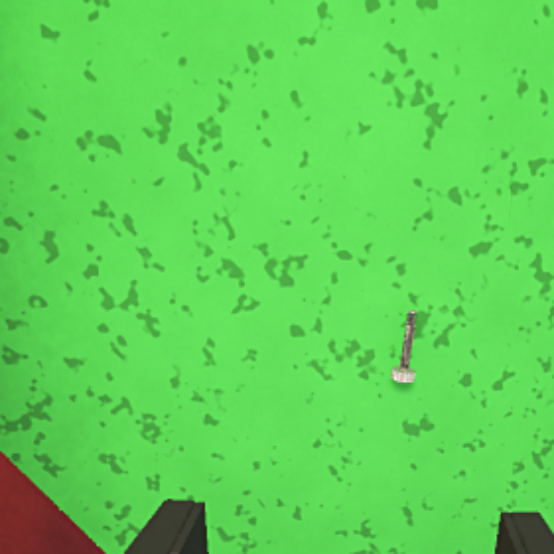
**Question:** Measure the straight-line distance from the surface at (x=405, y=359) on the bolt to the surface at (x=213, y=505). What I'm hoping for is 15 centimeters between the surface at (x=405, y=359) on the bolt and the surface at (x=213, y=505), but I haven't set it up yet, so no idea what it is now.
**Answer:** 13.5 centimeters

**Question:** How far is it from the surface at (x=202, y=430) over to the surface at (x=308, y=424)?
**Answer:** 5.6 centimeters

